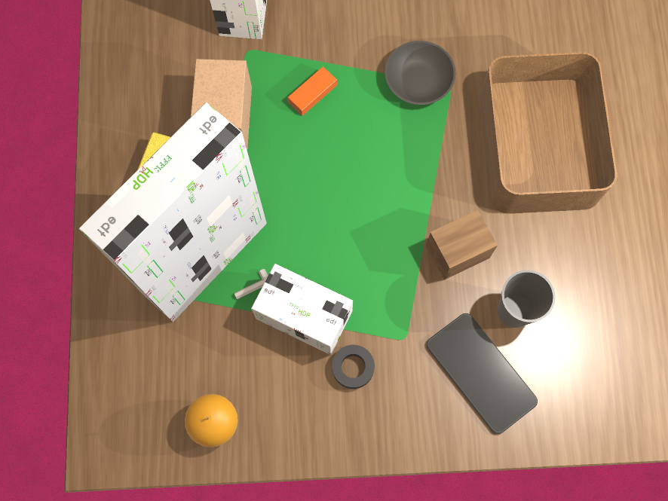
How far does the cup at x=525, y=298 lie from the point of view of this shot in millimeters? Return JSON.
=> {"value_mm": 1180}
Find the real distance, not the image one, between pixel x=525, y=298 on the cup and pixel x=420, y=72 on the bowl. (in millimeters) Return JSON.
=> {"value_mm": 367}
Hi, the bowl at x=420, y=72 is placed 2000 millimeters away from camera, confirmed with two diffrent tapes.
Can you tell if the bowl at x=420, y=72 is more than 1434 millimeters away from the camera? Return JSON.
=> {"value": true}
